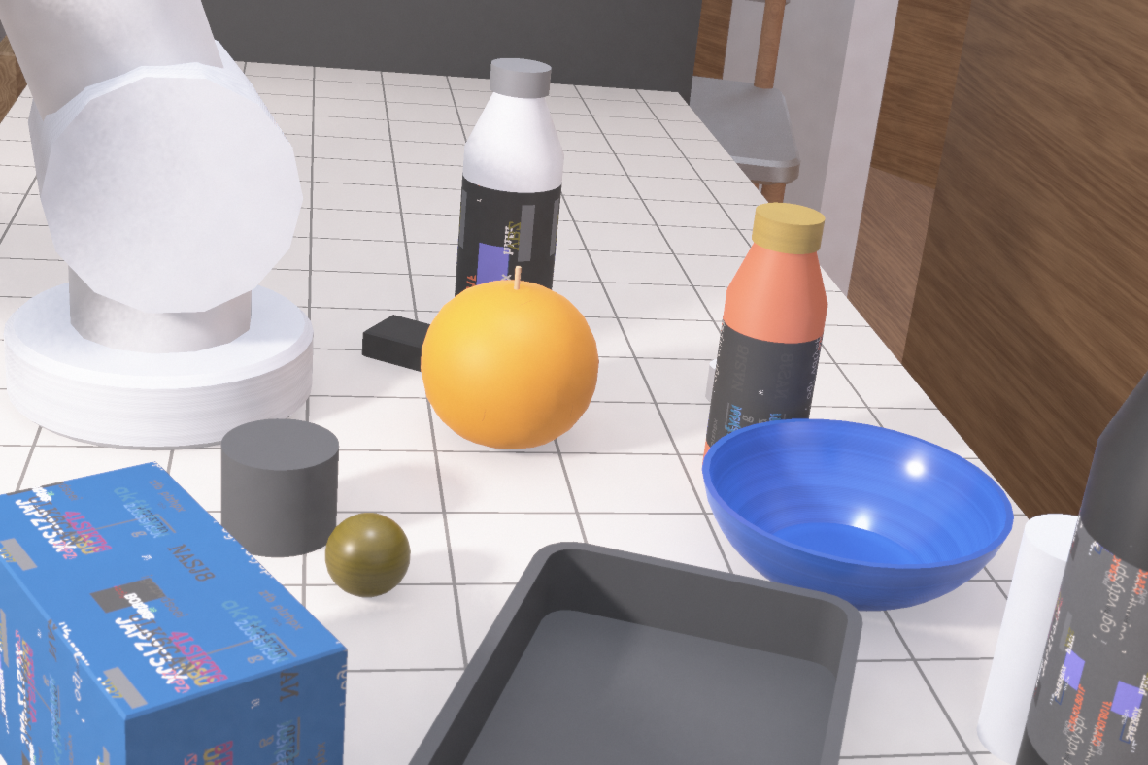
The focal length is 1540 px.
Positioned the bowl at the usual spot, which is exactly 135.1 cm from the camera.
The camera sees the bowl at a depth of 135.1 cm.
